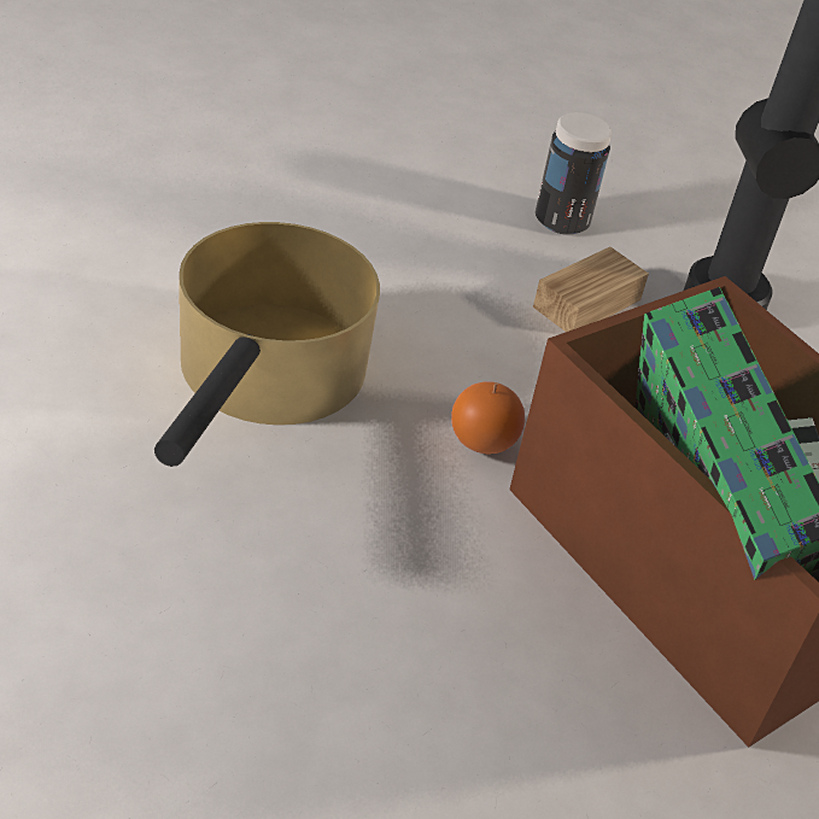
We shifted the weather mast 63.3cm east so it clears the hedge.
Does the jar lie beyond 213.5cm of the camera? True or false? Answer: false
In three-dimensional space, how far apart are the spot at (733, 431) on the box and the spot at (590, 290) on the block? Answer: 42.8cm
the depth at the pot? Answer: 124.8cm
